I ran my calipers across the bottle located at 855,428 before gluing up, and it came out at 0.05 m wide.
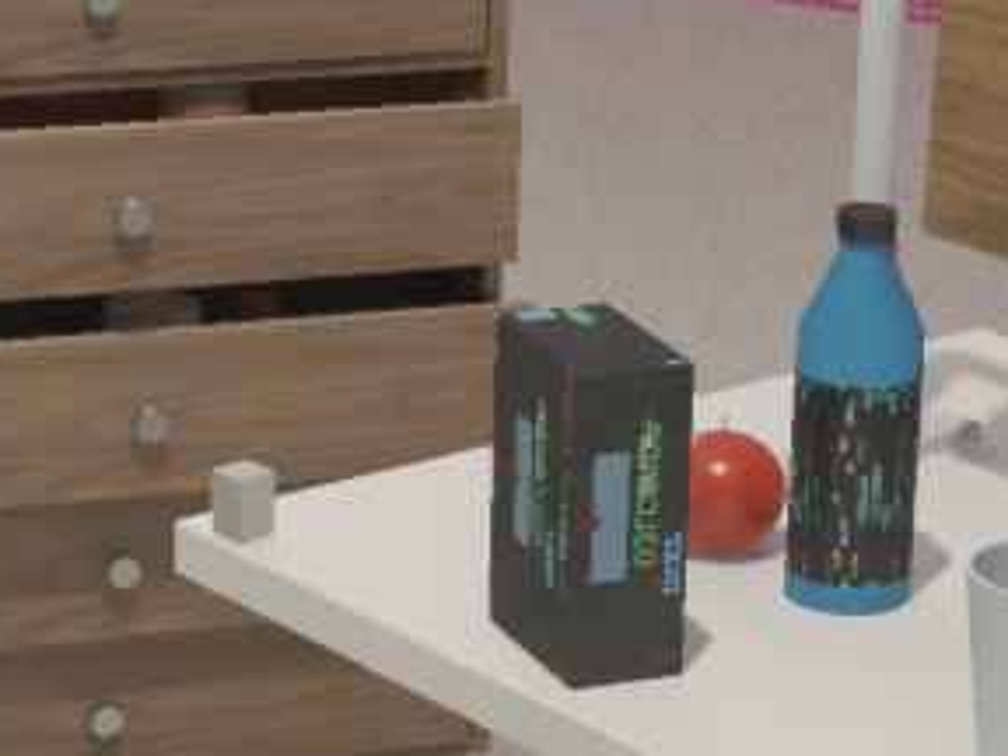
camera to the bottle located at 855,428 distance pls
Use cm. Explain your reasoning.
Physical size = 5.0 cm, as given
Edge pixels: (792, 405), (918, 412)
Apparent size = √((918 − 792)² + (412 − 405)²) = 126 px
Focal length ≈ 4840 px
Depth = focal length × physical size ÷ apparent size = 4840 × 5.0 ÷ 126 = 192.1 cm
